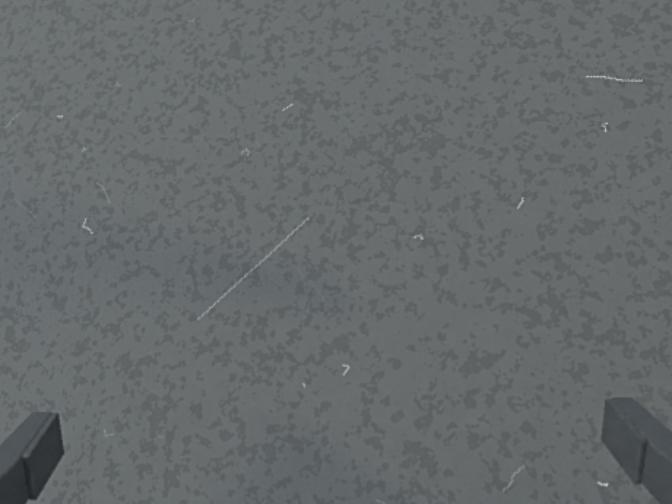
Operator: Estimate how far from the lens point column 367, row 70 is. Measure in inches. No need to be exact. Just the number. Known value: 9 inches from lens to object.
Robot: 9
